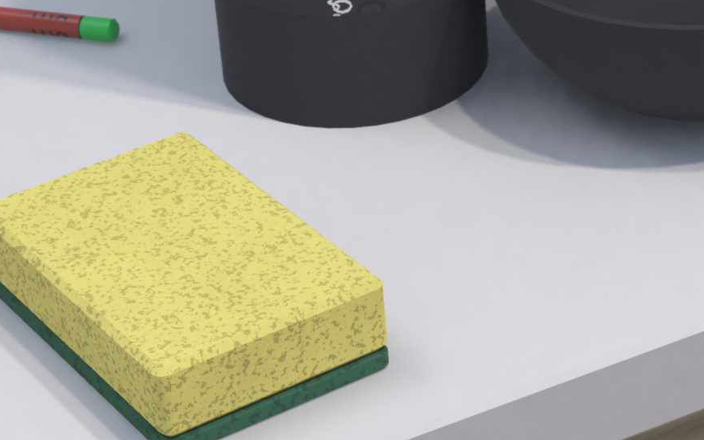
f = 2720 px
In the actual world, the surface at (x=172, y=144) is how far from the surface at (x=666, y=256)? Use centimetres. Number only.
14.8

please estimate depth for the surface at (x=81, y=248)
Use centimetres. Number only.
75.8

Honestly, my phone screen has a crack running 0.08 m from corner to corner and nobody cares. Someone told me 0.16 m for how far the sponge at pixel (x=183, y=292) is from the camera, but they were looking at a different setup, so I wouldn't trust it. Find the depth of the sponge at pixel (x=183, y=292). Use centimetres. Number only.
73.4

